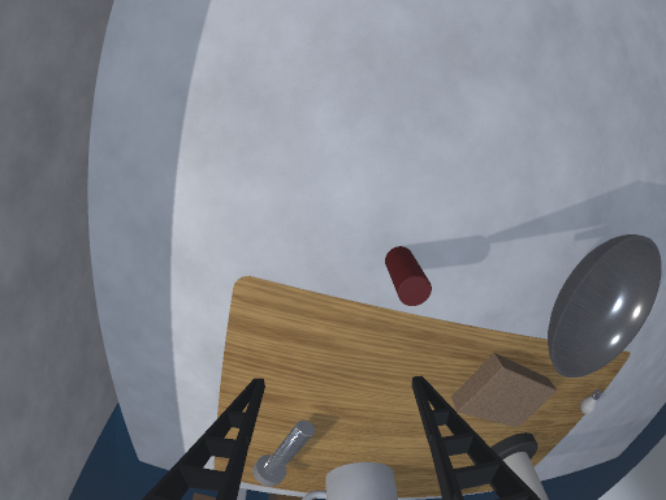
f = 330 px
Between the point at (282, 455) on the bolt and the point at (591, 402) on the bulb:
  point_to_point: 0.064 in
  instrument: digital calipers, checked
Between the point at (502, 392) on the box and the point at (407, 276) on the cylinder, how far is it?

~7.7 in.

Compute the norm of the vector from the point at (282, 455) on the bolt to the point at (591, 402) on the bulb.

I think there's been a mix-up: it looks like 16.1 in, not 0.064 in.

